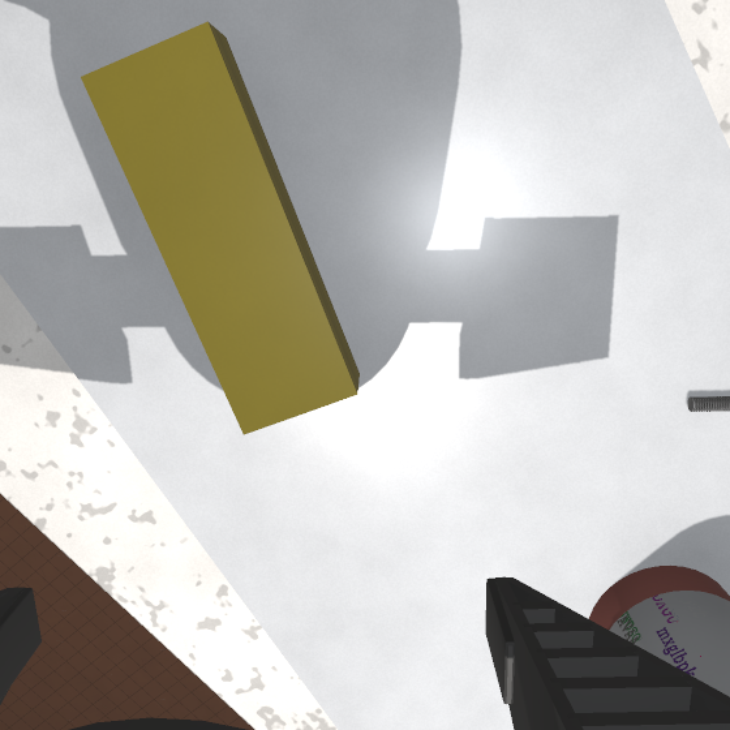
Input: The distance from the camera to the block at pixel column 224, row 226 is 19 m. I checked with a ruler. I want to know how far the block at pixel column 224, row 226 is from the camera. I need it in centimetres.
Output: Roughly 19 cm. The 19 m figure must have the wrong number or unit.
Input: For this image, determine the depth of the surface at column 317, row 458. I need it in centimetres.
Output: 23 cm
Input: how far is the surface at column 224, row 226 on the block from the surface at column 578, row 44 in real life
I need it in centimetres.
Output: 11 cm
